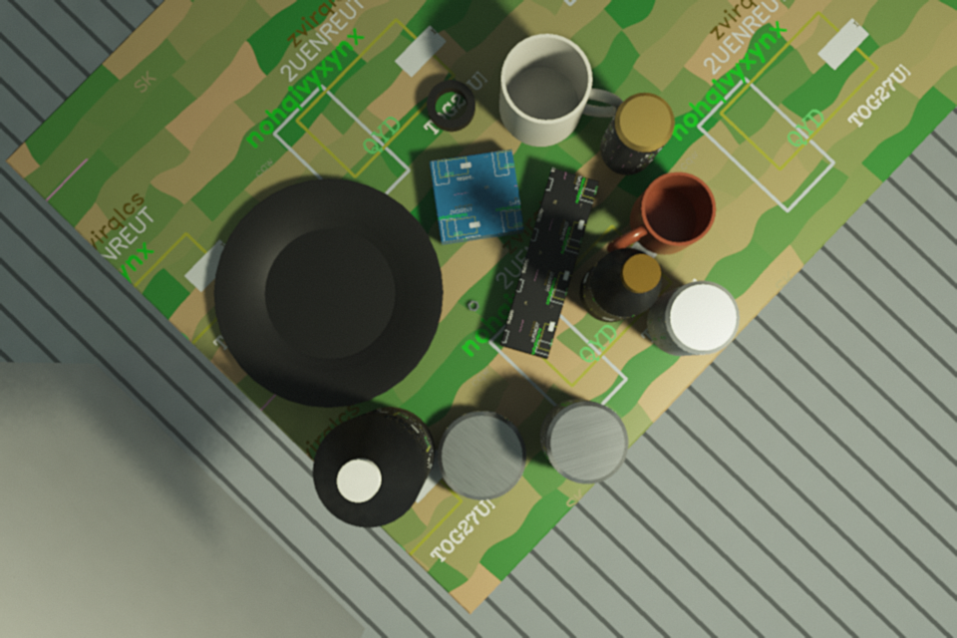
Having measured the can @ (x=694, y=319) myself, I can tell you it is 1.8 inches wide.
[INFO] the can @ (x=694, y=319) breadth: 1.8 inches
